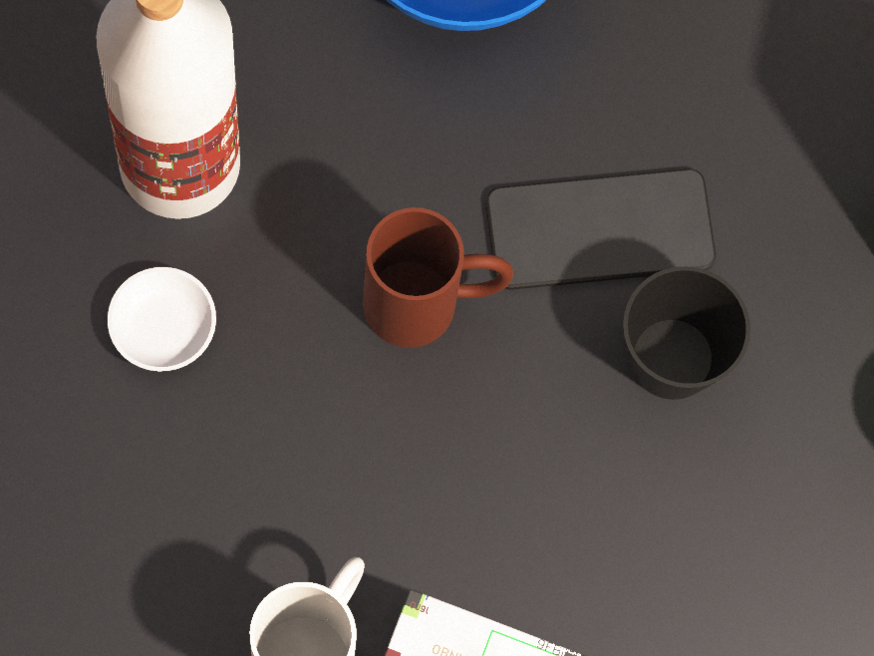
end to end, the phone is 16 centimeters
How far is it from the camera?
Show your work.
Actual span = 16.0 cm (your figure)
Endpoints: (490, 239), (709, 218)
Apparent span = sqrt((709 - 490)^2 + (239 - 218)^2) = 220 px
Focal length ≈ 2790 px
Distance = focal length * actual span / apparent span = 2790 * 16.0 / 220 = 202.9 cm
